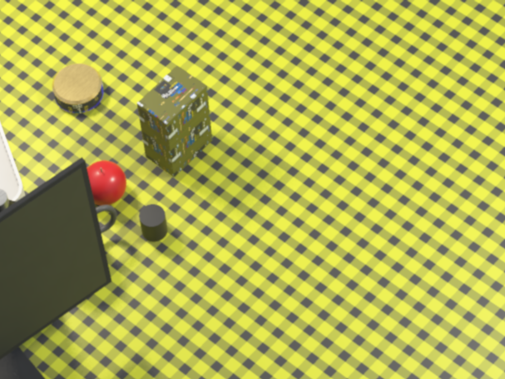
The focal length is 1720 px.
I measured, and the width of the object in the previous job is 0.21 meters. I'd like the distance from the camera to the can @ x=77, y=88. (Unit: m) 2.9 meters
